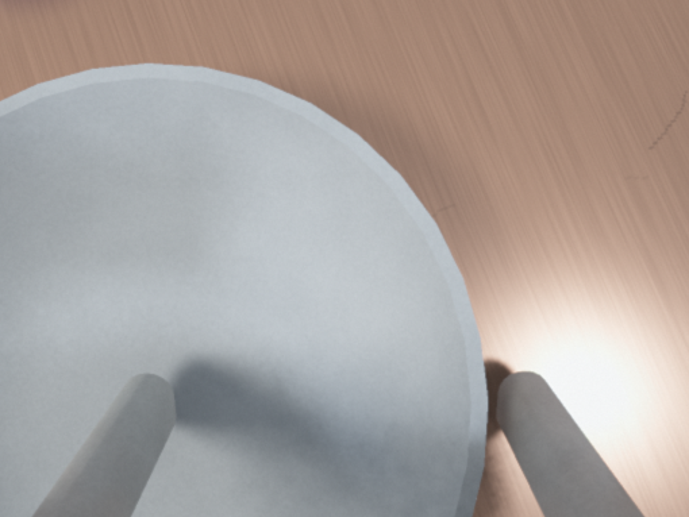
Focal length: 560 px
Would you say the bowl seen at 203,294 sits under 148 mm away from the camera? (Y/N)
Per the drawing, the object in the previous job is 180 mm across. Y
